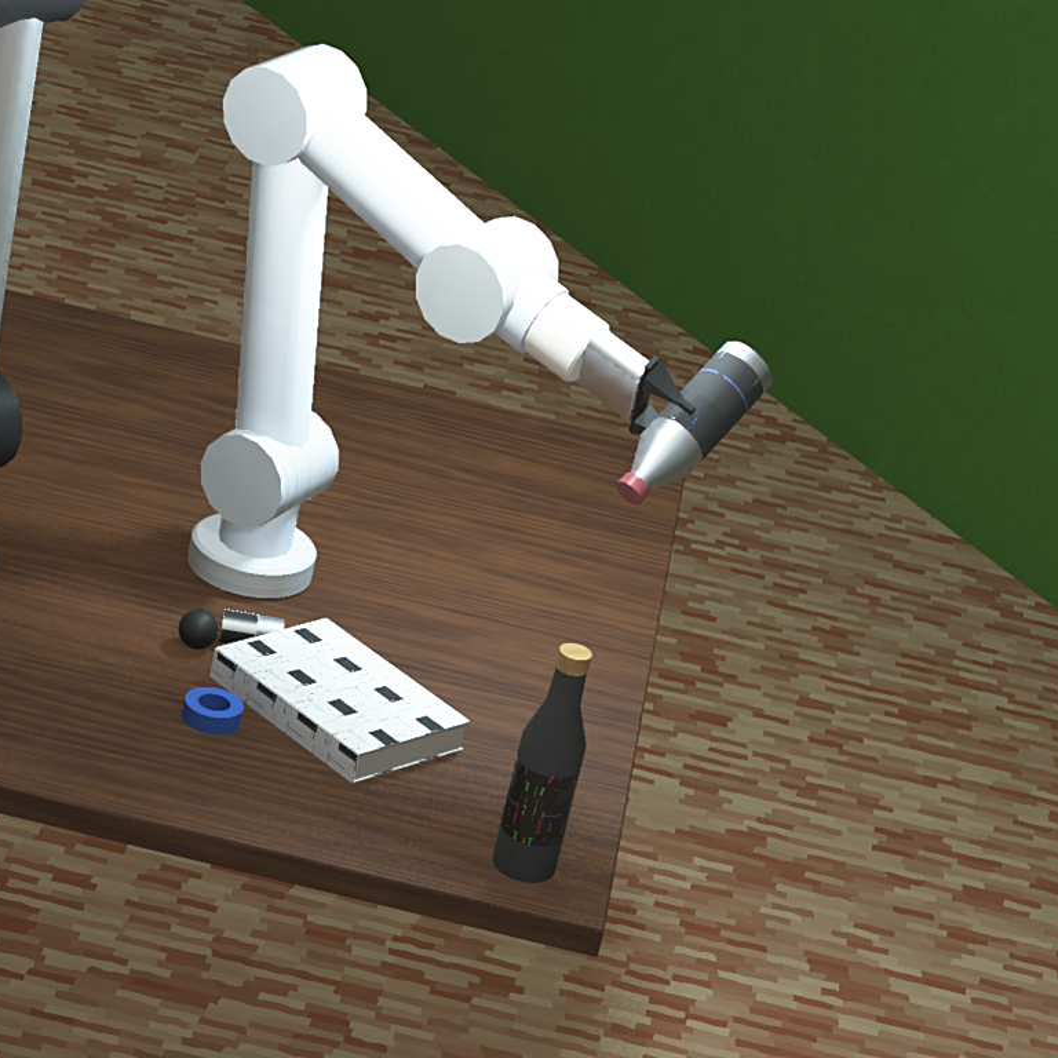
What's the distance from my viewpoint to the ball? 12.9 ft
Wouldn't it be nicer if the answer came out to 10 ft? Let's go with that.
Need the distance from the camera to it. 12.9 ft
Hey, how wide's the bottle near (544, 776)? 0.2 ft
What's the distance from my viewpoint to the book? 12.7 ft
